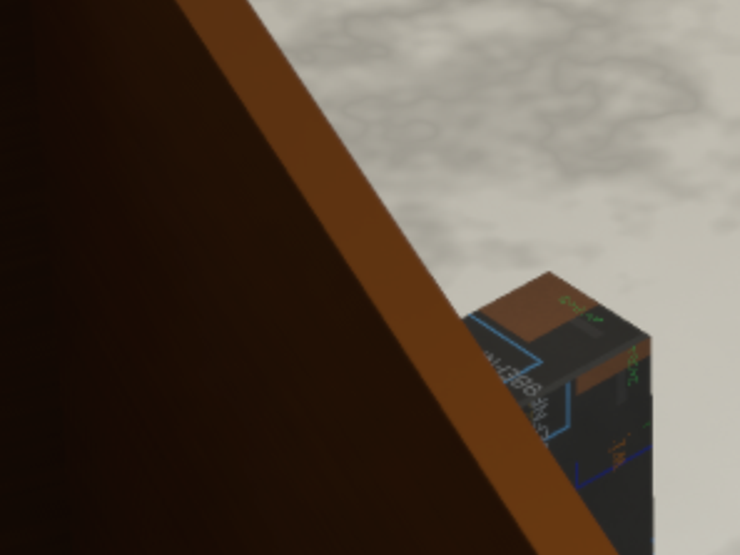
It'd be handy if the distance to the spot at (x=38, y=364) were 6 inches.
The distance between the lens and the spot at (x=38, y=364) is 43 inches.
